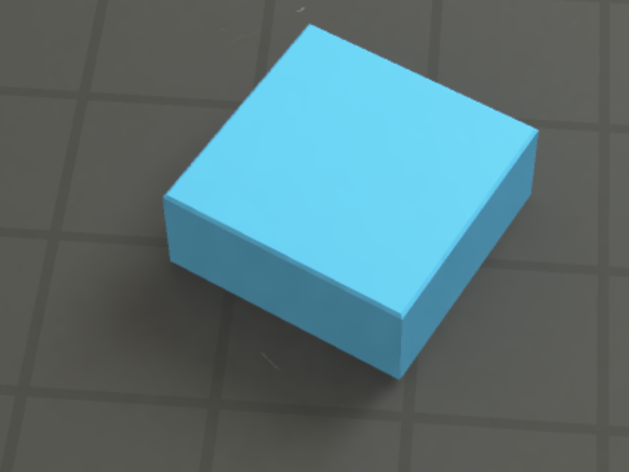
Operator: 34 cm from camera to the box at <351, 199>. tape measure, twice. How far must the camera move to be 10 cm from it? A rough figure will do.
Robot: 24 cm
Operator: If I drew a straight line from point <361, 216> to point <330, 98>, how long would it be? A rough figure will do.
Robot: 3 cm
